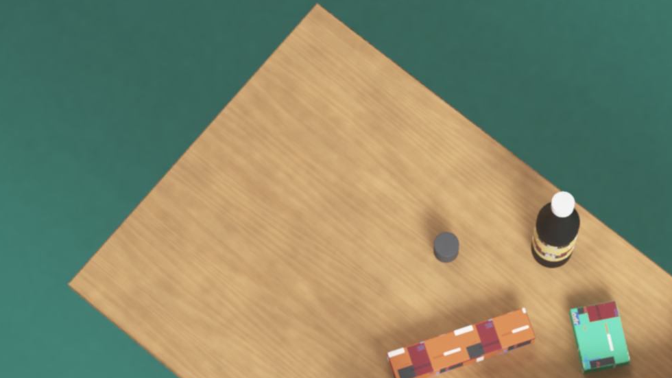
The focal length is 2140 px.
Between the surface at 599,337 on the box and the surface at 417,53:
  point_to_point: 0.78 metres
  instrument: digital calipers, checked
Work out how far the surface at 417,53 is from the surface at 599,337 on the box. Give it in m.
0.78
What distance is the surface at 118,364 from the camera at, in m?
2.77
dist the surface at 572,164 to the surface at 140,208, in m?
0.77
